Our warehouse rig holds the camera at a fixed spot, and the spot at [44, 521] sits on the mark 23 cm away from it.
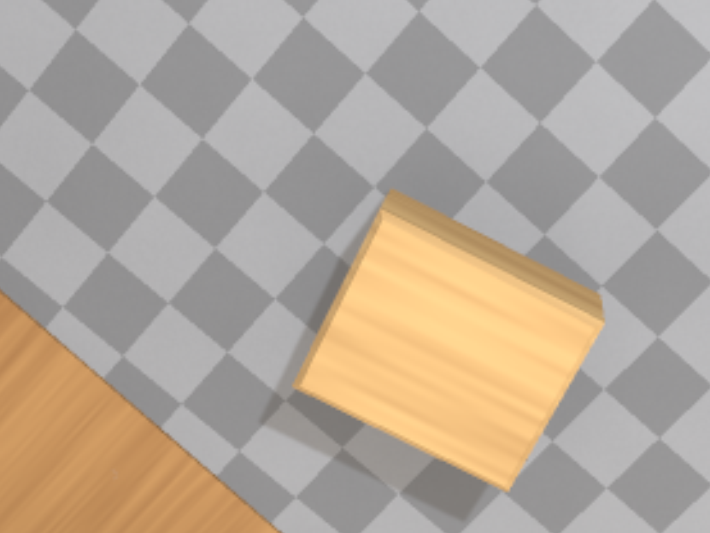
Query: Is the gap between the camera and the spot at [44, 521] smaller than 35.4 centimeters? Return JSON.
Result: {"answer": true}
